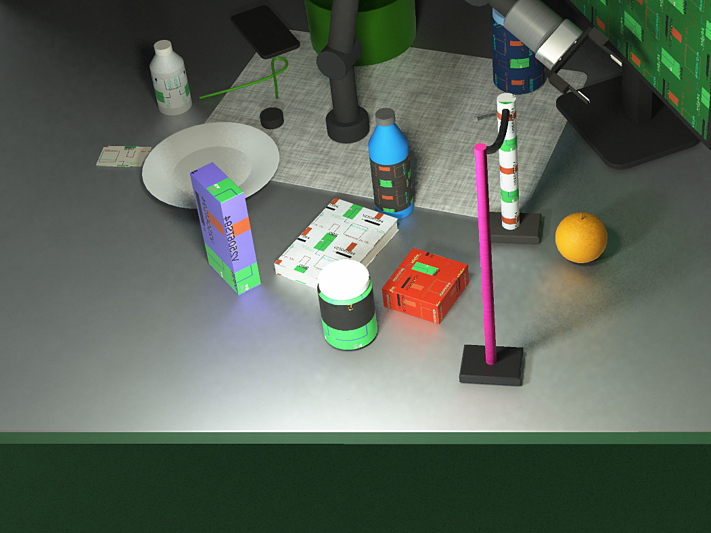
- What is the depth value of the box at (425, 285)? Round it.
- 2.3 m
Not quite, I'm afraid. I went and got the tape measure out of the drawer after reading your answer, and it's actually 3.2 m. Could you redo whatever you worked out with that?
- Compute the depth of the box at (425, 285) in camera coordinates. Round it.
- 3.2 m
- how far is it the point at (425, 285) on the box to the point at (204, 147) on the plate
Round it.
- 0.8 m
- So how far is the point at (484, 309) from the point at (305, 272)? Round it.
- 0.5 m
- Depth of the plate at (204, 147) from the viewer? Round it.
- 3.7 m
